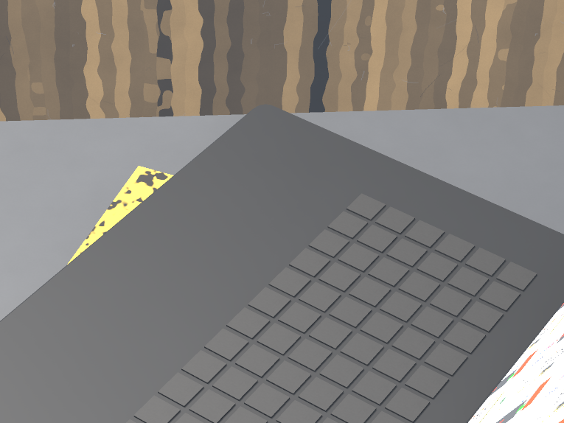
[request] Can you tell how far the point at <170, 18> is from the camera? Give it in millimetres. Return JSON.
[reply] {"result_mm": 1002}
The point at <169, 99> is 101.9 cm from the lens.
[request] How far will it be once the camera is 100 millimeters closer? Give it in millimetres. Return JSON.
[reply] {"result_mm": 919}
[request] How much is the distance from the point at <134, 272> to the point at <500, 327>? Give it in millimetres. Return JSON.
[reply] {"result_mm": 190}
